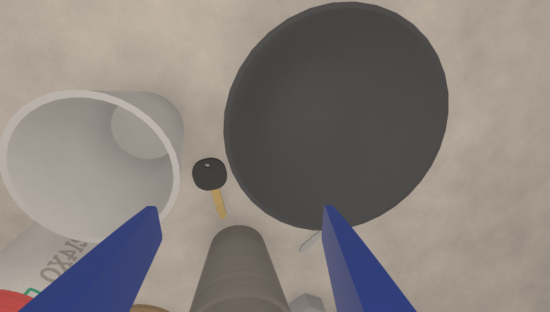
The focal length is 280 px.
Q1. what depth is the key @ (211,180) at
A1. The key @ (211,180) sits about 0.222 meters away.

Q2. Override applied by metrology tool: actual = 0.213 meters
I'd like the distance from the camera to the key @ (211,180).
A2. The depth is 0.213 meters.

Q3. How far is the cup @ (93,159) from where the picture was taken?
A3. It's 0.167 meters away.

